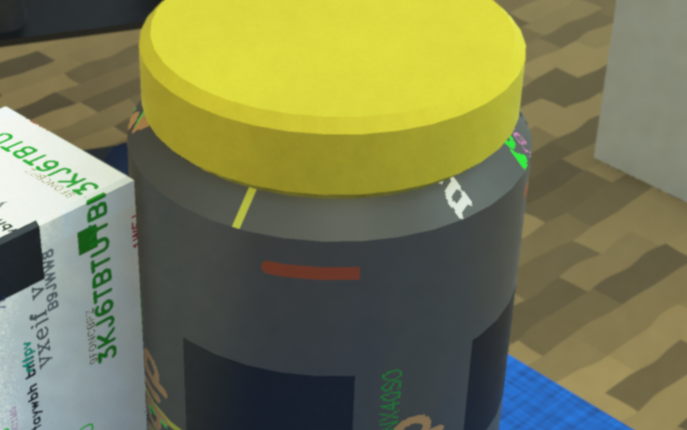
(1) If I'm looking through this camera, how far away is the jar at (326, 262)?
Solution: Approximately 249 millimetres.
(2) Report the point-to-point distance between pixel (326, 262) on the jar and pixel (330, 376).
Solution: I'd say 24 millimetres.
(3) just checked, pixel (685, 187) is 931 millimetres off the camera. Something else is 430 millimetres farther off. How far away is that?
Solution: That would be 1361 millimetres.
